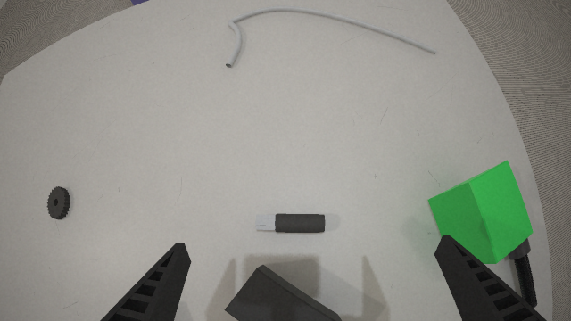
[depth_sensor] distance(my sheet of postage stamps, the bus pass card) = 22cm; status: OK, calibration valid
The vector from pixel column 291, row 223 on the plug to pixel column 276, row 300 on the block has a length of 5.9cm.
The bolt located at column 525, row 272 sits 15.5cm from the camera.
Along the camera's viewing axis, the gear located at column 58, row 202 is 20.3cm out.
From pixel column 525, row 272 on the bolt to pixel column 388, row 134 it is 19.6cm.
